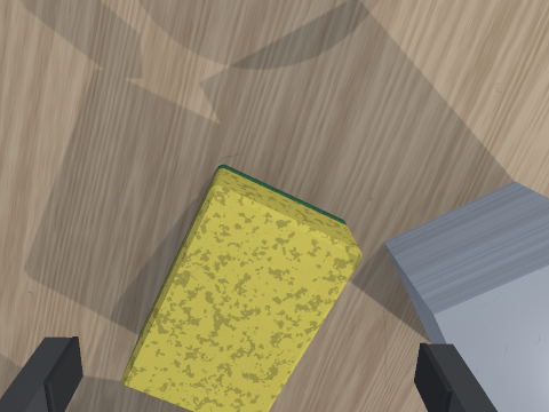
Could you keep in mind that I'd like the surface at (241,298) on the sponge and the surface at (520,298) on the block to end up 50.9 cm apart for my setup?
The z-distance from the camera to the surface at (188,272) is 16.7 cm.
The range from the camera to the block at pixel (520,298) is 14.7 cm.
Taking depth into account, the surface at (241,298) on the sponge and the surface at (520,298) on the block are 9.3 cm apart.
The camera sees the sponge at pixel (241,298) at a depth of 17.2 cm.
